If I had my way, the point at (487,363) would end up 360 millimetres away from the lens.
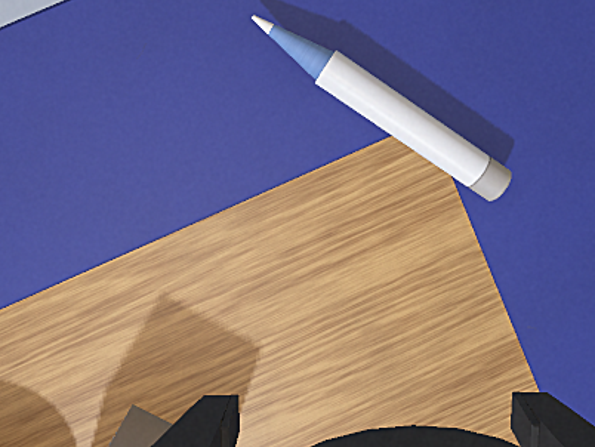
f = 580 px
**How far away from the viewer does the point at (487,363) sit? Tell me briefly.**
Its depth is about 308 millimetres.

